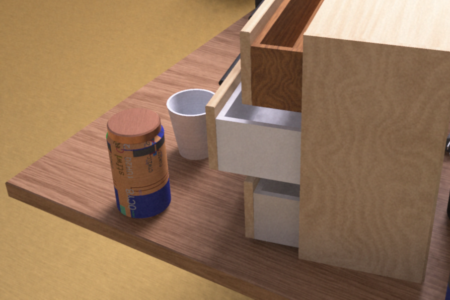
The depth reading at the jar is 89.7cm.
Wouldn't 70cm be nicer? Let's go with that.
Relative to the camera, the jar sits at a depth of 89.7cm.
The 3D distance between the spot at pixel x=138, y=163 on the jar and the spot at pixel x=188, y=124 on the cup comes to 15.1cm.
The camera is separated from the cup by 103cm.
